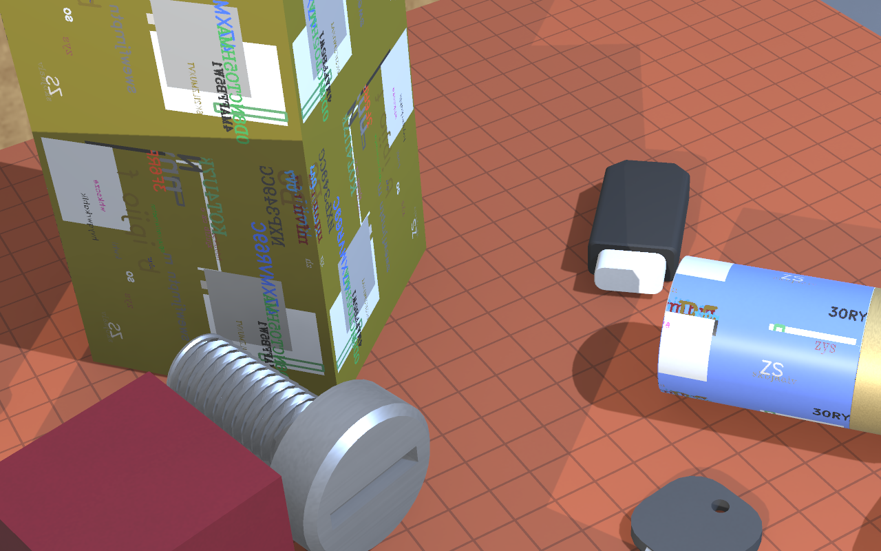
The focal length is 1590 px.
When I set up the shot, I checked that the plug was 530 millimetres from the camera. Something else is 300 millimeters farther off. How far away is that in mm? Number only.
830

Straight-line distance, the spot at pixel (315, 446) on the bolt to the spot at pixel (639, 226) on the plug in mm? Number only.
163

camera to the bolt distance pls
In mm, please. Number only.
416

